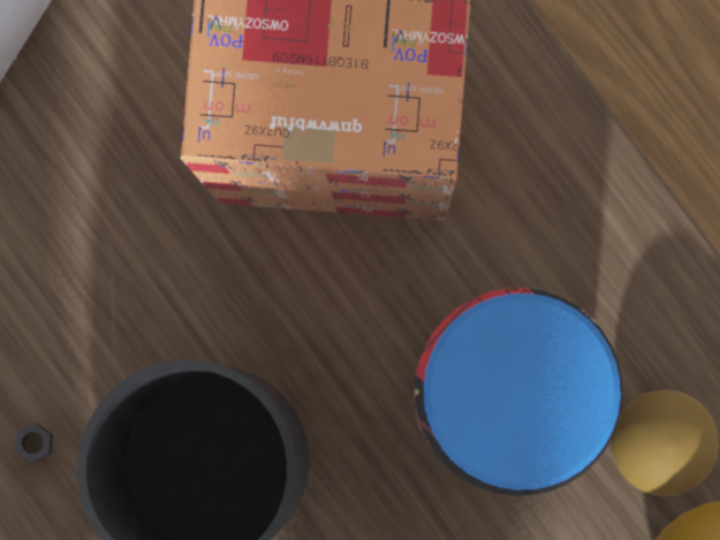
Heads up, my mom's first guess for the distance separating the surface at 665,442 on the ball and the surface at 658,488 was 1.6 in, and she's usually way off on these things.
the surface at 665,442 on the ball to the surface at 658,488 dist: 0.8 in
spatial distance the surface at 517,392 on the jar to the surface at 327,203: 5.7 in
